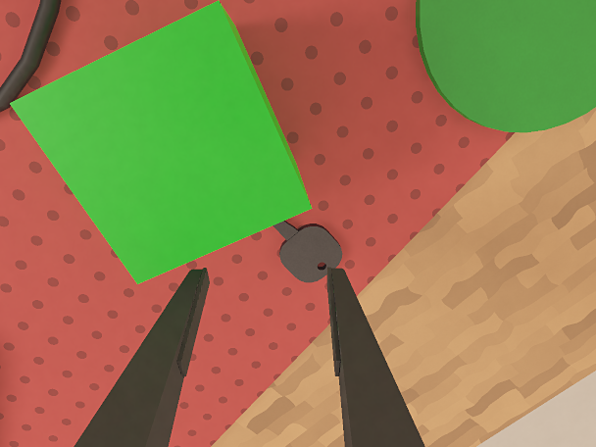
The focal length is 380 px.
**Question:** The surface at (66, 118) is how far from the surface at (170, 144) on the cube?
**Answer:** Measured in 3D, the distance from the surface at (170, 144) on the cube to the surface at (66, 118) is 1 in.

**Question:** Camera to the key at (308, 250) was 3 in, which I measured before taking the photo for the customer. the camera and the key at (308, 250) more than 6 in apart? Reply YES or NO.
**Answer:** NO.

